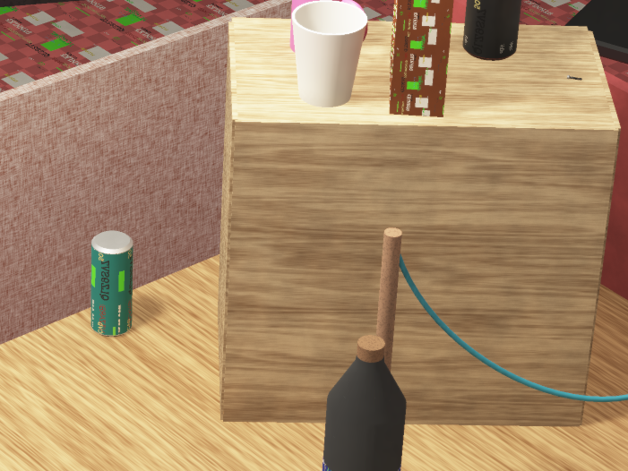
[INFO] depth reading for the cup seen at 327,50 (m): 2.97
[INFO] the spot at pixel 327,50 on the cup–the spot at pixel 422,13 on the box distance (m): 0.12
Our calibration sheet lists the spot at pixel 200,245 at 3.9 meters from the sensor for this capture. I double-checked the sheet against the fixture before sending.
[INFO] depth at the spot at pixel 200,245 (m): 3.9
